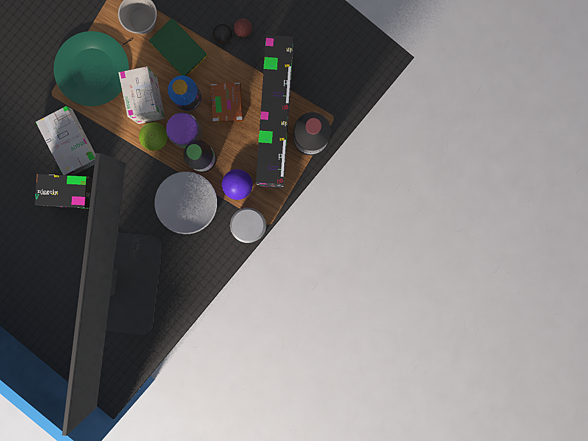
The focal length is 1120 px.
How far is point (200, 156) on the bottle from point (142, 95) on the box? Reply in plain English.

0.2 m

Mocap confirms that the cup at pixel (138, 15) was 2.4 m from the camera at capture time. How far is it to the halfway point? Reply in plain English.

It works out to 1.2 m.

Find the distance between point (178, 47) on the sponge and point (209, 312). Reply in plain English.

I get 0.9 m.

